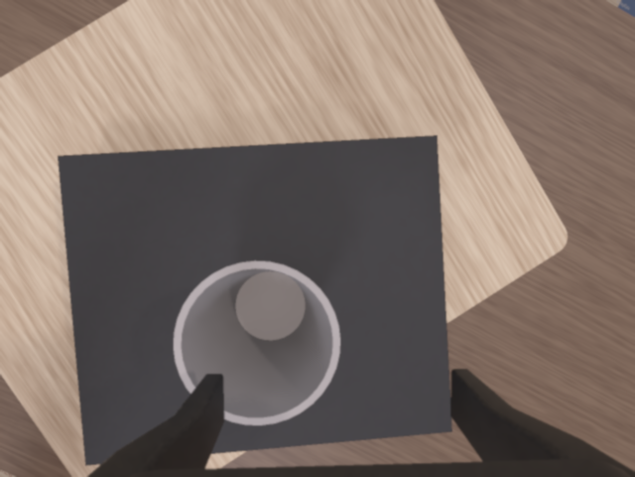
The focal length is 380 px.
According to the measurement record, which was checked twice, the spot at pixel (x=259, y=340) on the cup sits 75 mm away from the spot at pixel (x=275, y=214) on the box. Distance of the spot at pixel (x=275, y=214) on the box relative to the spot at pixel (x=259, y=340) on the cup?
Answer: 75 mm
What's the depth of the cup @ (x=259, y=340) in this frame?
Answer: approximately 224 mm
